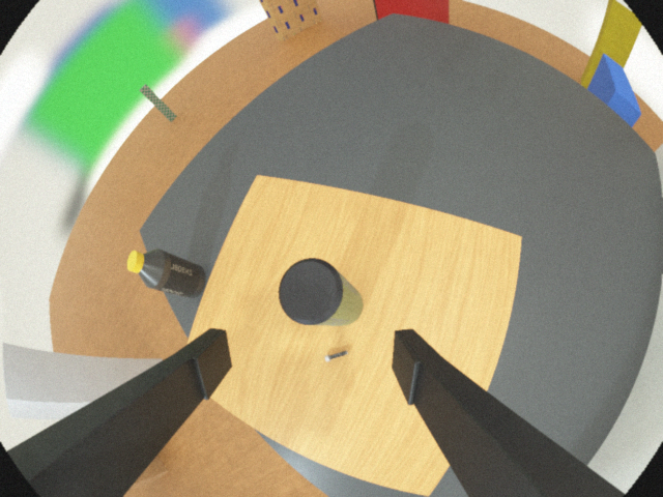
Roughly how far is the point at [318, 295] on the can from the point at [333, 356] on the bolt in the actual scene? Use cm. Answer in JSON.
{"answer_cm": 14.3}
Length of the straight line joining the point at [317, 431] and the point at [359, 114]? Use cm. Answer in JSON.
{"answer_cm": 52.4}
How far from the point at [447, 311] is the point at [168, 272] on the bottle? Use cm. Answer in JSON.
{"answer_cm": 38.4}
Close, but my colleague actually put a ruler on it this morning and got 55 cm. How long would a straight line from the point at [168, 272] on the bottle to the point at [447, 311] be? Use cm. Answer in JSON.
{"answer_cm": 55}
